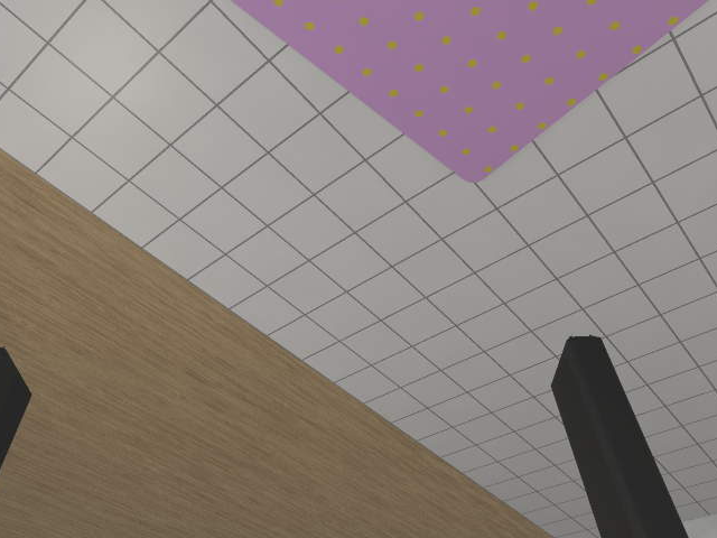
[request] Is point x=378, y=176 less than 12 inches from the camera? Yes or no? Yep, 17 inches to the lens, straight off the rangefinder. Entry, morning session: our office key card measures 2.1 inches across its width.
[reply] no
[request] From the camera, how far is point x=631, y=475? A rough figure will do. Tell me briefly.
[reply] The z-distance from the camera to point x=631, y=475 is 3 inches.
